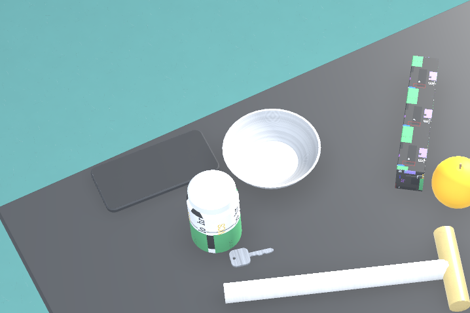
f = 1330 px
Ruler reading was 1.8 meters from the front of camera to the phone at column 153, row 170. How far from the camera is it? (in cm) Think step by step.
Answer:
Distance from the camera ≈ 180.0 cm (your figure)
So the depth is 180.0 cm.
